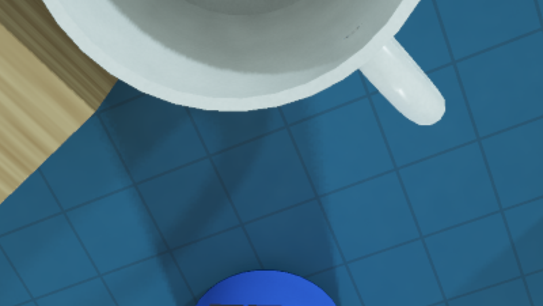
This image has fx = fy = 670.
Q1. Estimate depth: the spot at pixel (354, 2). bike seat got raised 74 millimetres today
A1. Around 178 millimetres

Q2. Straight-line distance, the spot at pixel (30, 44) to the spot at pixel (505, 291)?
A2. Around 208 millimetres

